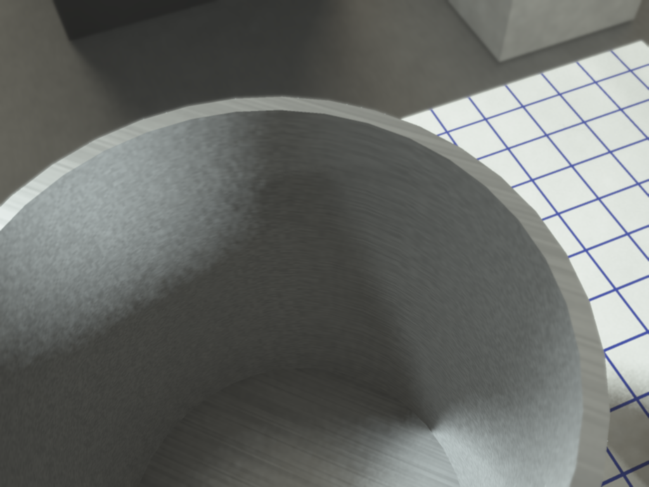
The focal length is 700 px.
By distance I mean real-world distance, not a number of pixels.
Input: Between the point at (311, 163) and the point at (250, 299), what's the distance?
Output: 47 millimetres
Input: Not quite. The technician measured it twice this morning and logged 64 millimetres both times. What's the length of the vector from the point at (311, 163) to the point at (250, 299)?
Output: I get 64 millimetres.
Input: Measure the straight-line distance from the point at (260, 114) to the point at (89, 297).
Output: Straight line: 61 millimetres.
